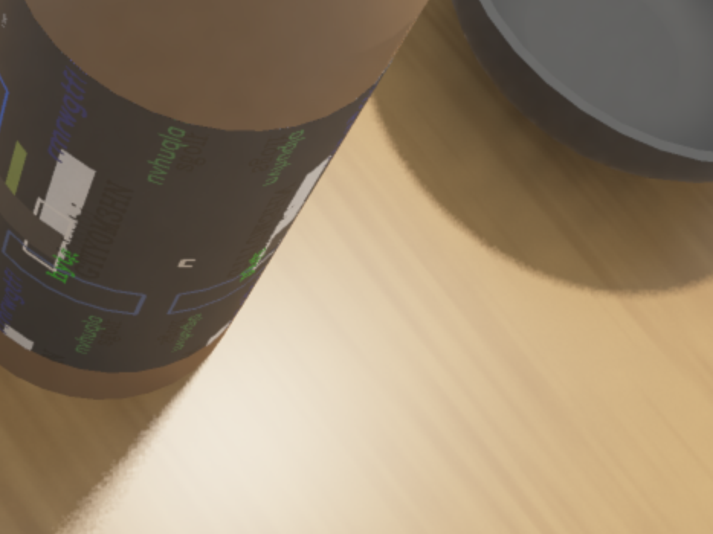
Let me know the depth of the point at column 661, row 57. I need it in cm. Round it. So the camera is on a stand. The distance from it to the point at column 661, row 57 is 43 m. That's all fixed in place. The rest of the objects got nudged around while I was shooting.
43 m can't be right. It looks like about 43 centimeters.
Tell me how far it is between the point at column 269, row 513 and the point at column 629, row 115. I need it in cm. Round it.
16 centimeters.
